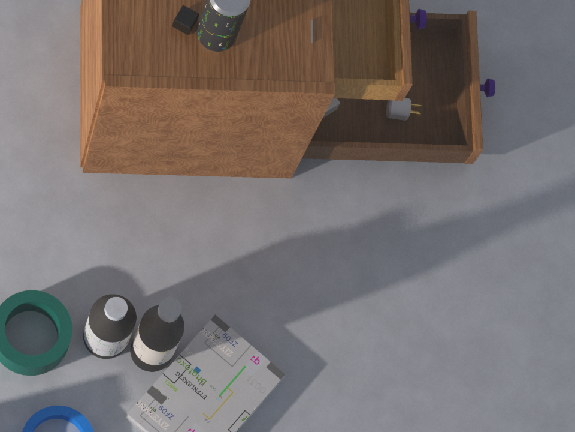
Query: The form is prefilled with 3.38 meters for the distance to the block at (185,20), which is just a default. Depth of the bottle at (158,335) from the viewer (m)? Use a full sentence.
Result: The scene depth at the bottle at (158,335) is 3.39 meters.
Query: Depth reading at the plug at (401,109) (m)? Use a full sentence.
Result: The plug at (401,109) is at a depth of 3.67 meters.
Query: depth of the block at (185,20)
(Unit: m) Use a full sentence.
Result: The scene depth at the block at (185,20) is 3.29 meters.
